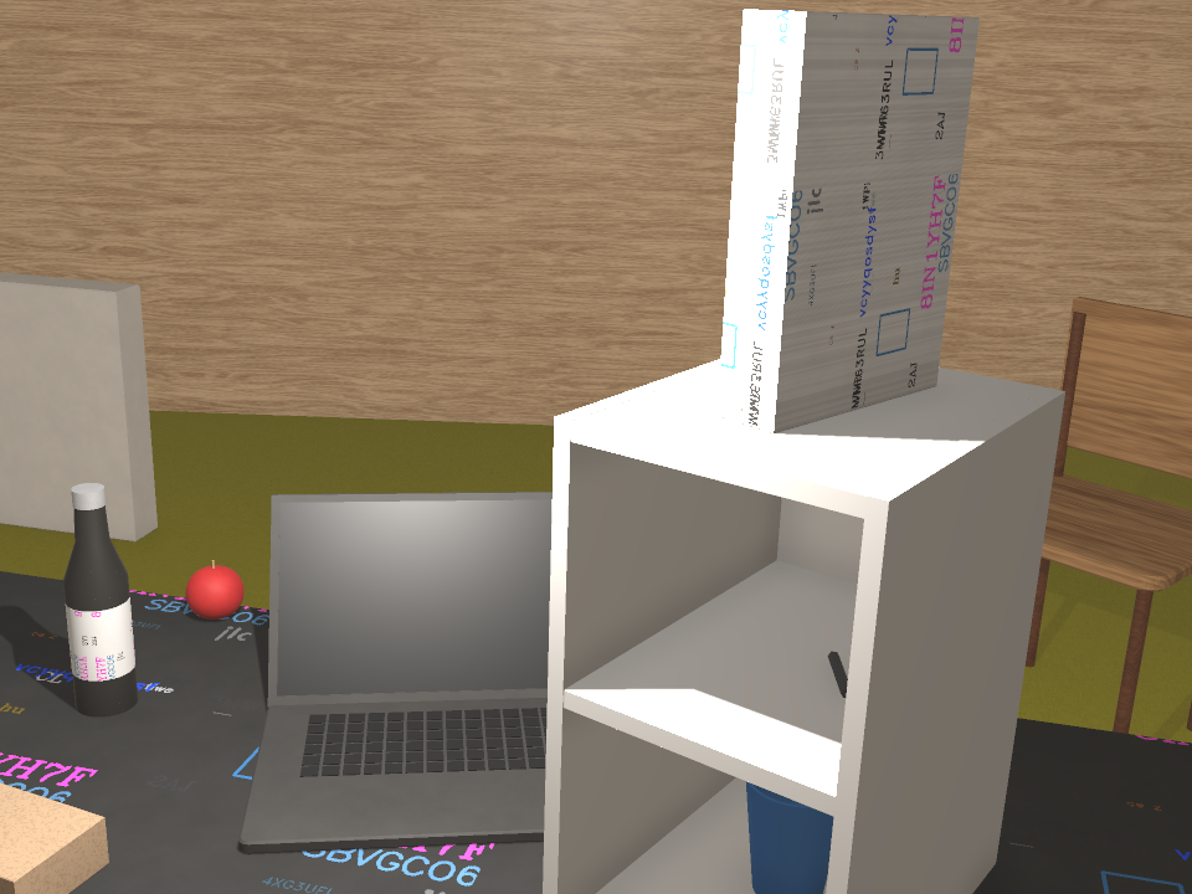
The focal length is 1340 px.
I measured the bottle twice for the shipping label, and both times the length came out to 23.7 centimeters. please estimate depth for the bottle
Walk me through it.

Actual span: about 23.7 cm (from the question)
Edge pixels: (87, 483), (108, 715)
Apparent span = sqrt((108 - 87)^2 + (715 - 483)^2) = 233 px
Distance from the camera = focal length * actual span / apparent span = 1340 * 23.7 / 233 = 136.3 cm
